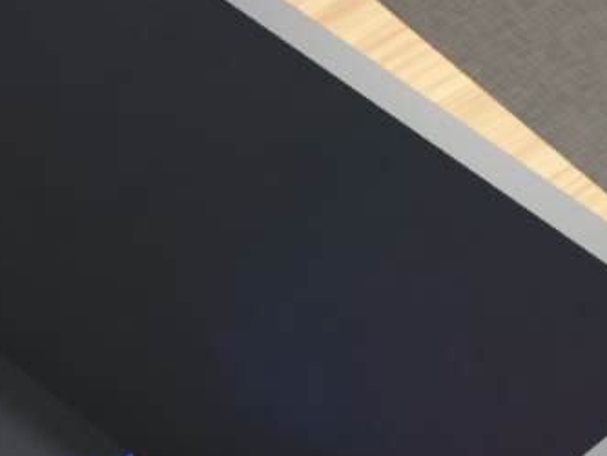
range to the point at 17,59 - 1.224 meters
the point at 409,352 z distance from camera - 1.154 meters
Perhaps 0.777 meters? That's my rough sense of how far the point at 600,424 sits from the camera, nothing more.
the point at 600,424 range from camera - 1.104 meters
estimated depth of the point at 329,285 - 1.166 meters
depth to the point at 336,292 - 1.165 meters
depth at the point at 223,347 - 1.228 meters
